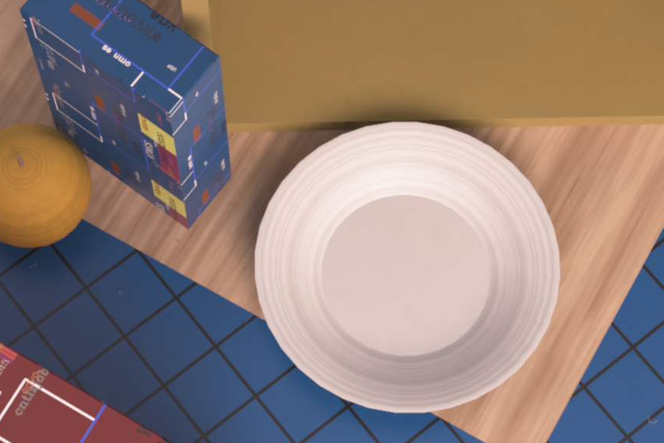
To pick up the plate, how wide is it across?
0.153m
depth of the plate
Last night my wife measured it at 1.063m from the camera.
1.063m
